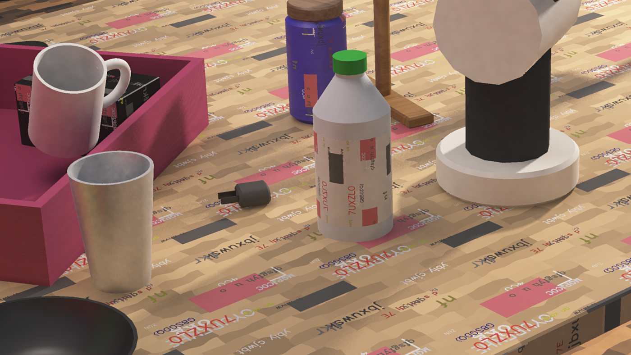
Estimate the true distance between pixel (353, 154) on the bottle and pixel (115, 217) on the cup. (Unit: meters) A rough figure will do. ~0.2 m.
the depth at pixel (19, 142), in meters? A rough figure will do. ~1.7 m.
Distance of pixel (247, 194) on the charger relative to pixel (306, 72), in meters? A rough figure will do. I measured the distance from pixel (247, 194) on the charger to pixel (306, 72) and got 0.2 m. 0.2 m.
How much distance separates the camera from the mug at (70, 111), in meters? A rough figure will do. ~1.4 m.
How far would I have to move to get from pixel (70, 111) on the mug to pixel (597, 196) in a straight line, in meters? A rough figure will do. ~0.5 m.
